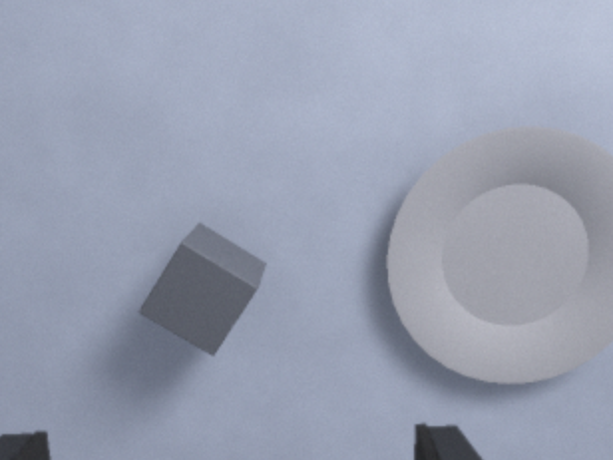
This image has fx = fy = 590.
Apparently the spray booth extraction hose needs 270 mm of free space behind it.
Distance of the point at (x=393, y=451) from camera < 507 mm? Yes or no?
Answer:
yes
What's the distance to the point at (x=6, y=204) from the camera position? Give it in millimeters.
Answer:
about 380 mm
